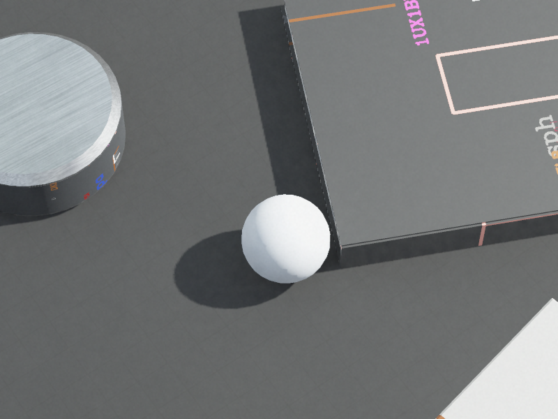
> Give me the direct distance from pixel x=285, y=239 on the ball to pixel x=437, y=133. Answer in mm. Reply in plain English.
The distance from pixel x=285, y=239 on the ball to pixel x=437, y=133 is 99 mm.
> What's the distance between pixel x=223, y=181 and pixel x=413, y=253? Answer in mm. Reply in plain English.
Taking depth into account, pixel x=223, y=181 and pixel x=413, y=253 are 97 mm apart.
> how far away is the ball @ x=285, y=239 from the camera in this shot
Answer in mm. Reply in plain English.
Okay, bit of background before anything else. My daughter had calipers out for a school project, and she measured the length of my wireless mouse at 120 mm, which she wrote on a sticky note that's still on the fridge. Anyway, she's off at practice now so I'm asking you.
Measured from the camera, the ball @ x=285, y=239 is 801 mm away.
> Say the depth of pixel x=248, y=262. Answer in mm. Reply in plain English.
Measured from the camera, pixel x=248, y=262 is 817 mm away.
